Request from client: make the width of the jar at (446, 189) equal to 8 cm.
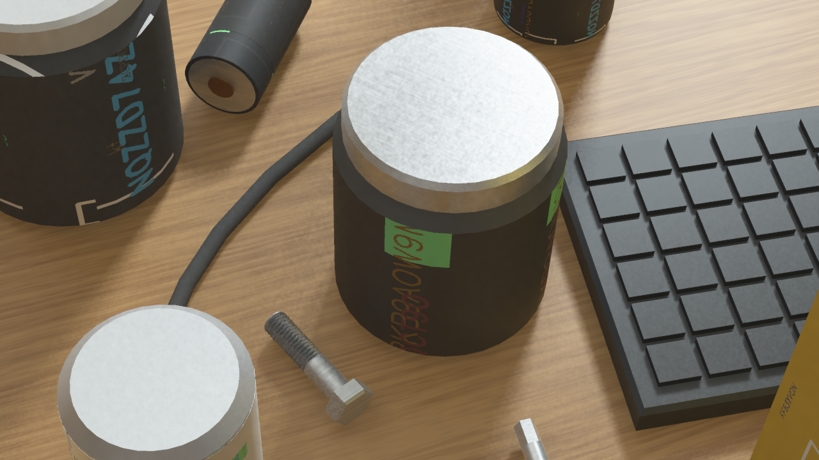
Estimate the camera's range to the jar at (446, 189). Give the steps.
Actual size ≈ 7.9 cm
Edge pixels: (333, 191), (561, 191)
Apparent size = 561 - 333 = 228 px
Focal length ≈ 1570 px
Depth = focal length · actual size / apparent size = 1570 · 7.9 / 228 = 54.4 cm
